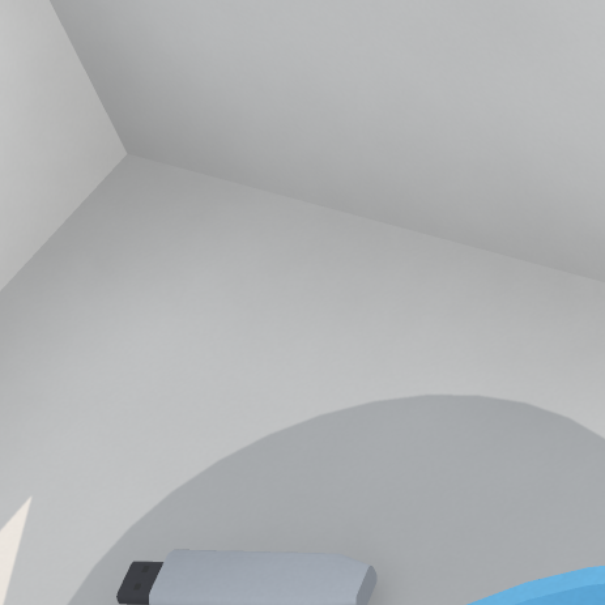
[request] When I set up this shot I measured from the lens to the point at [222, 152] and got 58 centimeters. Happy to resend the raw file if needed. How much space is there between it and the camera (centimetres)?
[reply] 58
